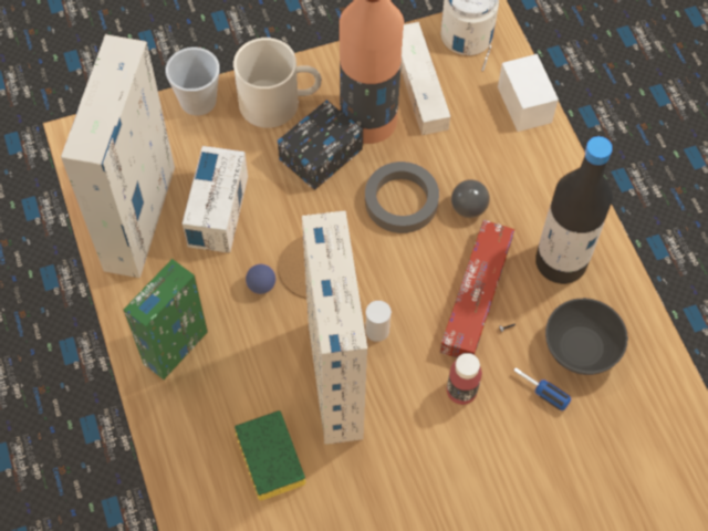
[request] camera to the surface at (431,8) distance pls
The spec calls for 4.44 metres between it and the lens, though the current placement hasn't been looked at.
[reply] The depth is 3.17 metres.
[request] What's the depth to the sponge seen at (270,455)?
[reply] Maybe 1.62 metres.
